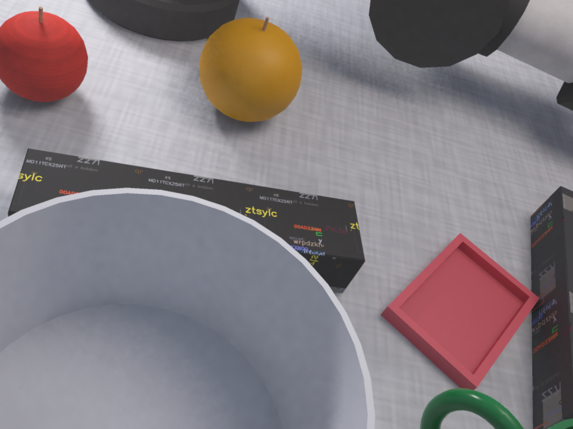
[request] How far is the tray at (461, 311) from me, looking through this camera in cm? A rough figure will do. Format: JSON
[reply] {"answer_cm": 39}
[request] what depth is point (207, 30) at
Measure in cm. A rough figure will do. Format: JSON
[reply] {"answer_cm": 49}
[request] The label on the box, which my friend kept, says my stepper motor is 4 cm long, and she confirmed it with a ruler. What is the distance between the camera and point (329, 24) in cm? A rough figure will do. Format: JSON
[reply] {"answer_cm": 58}
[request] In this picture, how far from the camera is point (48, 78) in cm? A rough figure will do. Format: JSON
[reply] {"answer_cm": 37}
